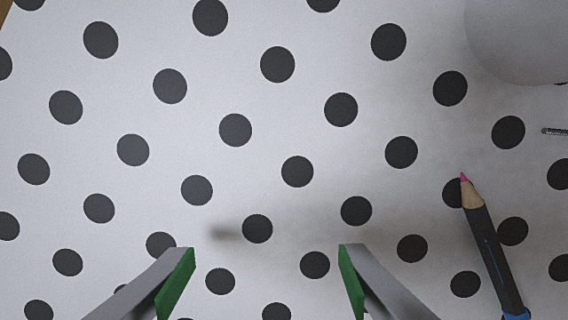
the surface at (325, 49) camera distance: 11.8cm
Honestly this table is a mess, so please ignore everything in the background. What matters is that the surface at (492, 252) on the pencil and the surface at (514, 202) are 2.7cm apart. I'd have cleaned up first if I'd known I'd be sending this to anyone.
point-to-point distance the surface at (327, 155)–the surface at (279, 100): 3.3cm
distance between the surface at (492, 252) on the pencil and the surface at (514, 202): 2.7cm
